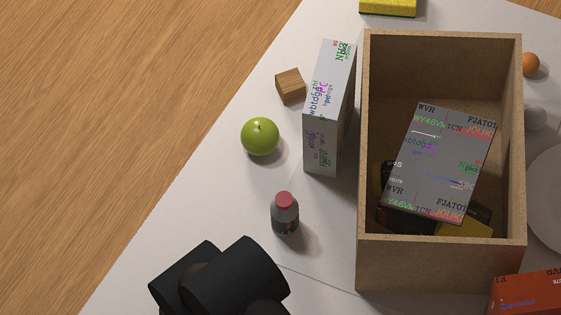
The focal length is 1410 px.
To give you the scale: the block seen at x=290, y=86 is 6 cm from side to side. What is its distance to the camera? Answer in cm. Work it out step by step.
Real size = 6.0 cm (your figure)
Edge pixels: (277, 90), (303, 81)
Apparent size = sqrt((303 - 277)**2 + (90 - 81)**2) = 28 px
Depth = focal length * real size / apparent size = 1410 * 6.0 / 28 = 302.1 cm
